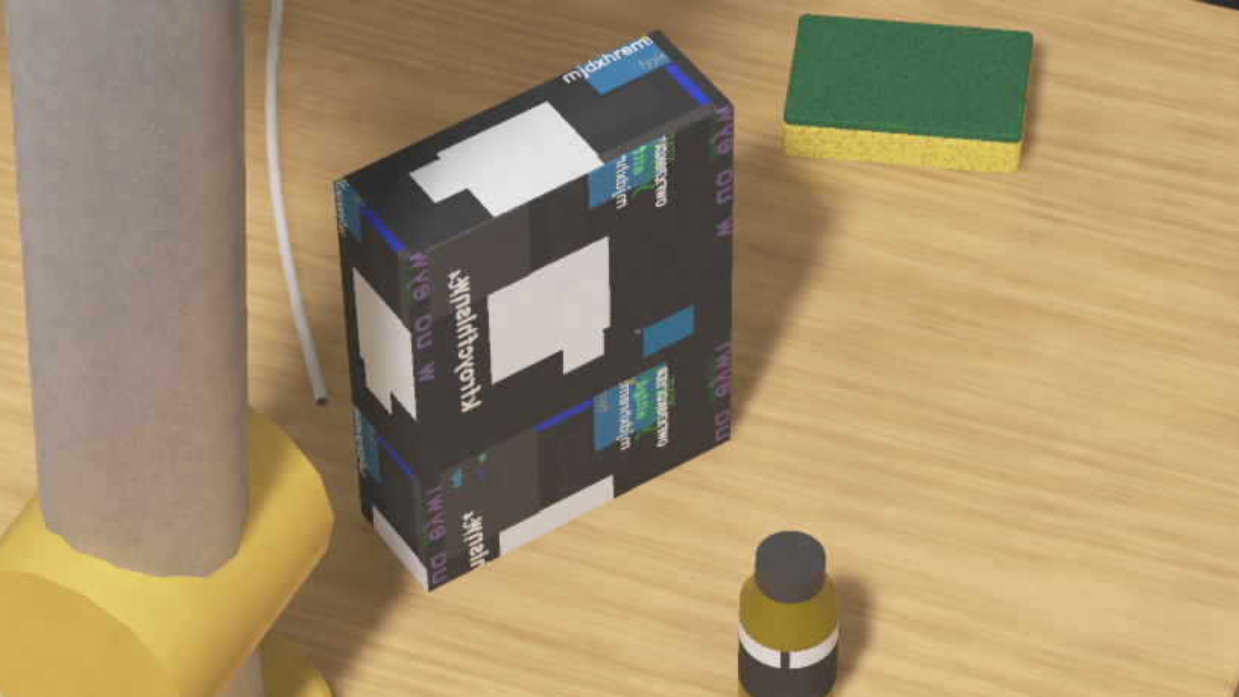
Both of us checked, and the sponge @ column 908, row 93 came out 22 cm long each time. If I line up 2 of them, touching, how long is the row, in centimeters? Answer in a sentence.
That would be 44cm.

